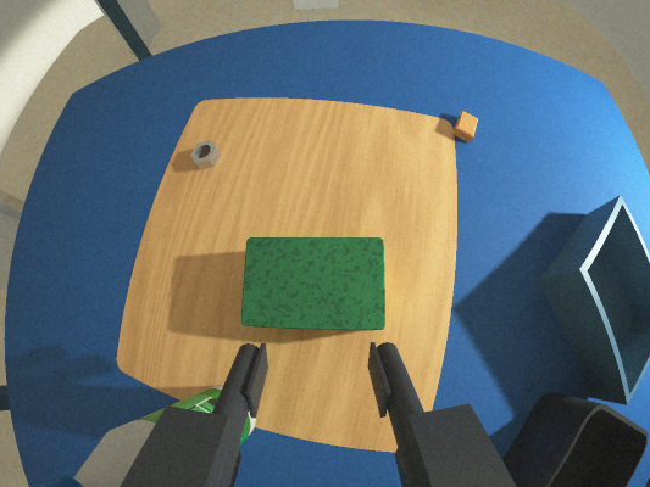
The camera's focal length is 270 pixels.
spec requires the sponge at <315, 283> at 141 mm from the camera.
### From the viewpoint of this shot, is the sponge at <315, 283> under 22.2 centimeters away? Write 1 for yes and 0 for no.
1

